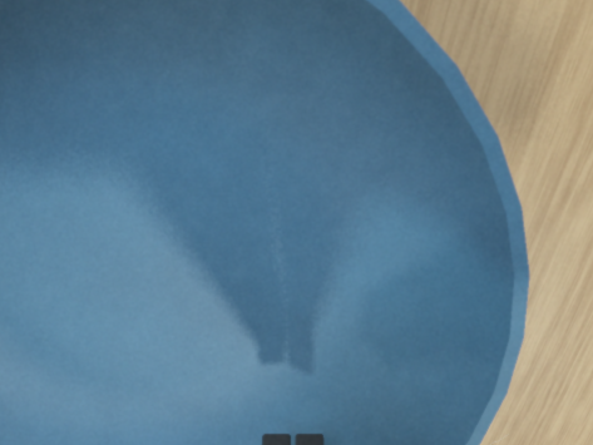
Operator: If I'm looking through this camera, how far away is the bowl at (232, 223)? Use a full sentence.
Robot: The camera sees the bowl at (232, 223) at a depth of 135 millimeters.
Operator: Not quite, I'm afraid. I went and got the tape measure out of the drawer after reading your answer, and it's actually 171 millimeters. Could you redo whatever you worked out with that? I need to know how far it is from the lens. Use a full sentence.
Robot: The bowl at (232, 223) is at a depth of 171 millimeters.
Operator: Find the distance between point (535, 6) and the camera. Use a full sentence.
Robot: In camera coordinates, point (535, 6) has a depth of 153 millimeters.
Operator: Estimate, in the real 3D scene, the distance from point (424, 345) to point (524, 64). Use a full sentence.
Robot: In the real scene, point (424, 345) and point (524, 64) are separated by 87 millimeters, point to point.
